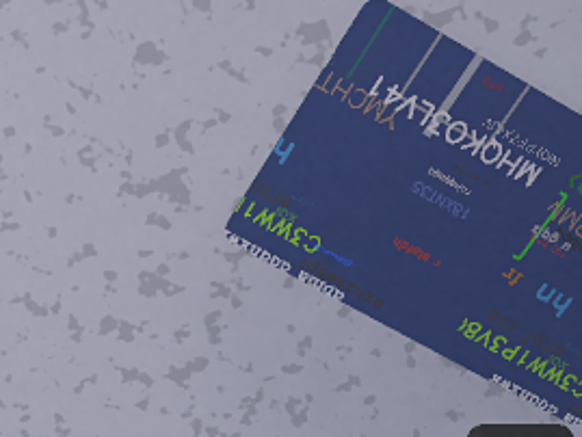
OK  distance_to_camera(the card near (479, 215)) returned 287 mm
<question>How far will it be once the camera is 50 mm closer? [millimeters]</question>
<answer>237 mm</answer>
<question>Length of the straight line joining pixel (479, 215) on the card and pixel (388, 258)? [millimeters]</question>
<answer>25 mm</answer>
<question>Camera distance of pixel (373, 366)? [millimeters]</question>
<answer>302 mm</answer>
